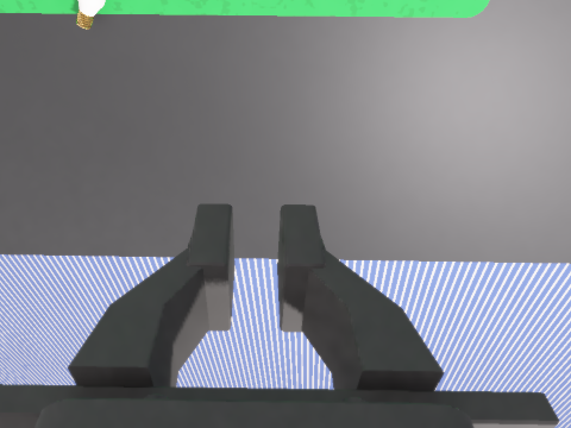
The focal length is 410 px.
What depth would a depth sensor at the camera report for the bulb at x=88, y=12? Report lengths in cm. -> 30.1 cm.
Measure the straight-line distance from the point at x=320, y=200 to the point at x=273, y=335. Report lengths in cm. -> 205.6 cm.
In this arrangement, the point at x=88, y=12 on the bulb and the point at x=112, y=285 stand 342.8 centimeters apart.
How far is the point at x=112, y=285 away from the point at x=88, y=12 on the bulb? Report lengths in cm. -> 342.8 cm.
